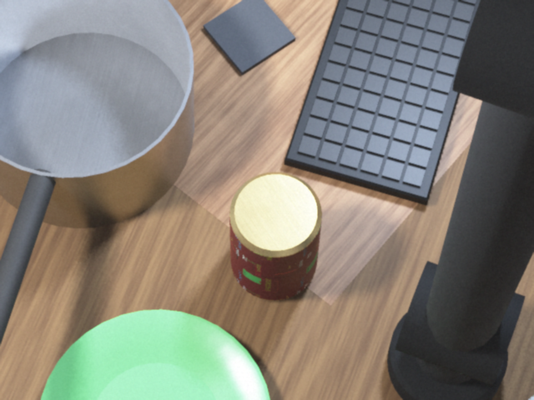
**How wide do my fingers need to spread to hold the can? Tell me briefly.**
0.07m, roughly.

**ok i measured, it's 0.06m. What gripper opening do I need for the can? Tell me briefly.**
0.06m wide.

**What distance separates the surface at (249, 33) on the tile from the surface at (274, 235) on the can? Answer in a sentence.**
It comes to 0.22m.

